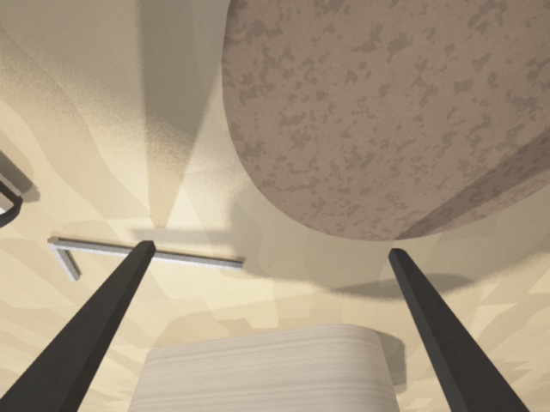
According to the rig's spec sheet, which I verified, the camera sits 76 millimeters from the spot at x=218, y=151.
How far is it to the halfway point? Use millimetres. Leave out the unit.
38

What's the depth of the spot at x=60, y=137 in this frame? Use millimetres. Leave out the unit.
73

